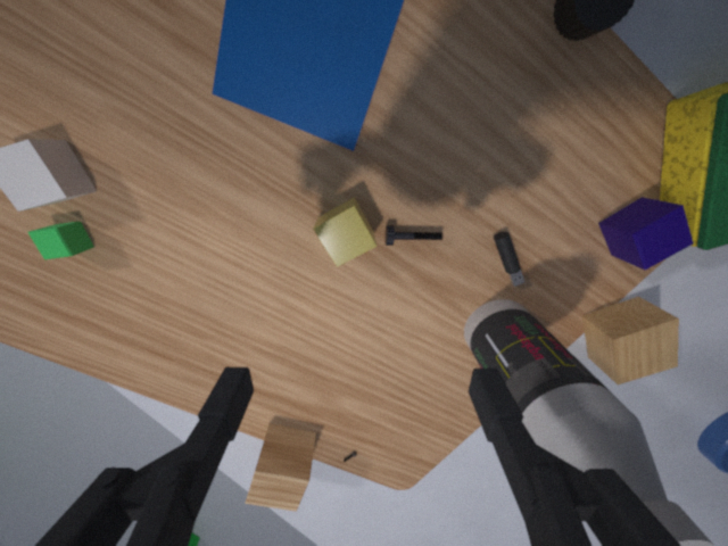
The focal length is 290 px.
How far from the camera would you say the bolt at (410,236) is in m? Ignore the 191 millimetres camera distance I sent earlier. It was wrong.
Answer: Looks like 0.205 meters.
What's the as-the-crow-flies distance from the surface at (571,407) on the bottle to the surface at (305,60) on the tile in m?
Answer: I'd say 0.232 meters.
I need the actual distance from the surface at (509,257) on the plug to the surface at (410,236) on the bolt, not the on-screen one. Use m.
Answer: My estimate is 0.075 meters.
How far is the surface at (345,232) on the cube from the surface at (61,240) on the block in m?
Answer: They're about 0.184 meters apart.
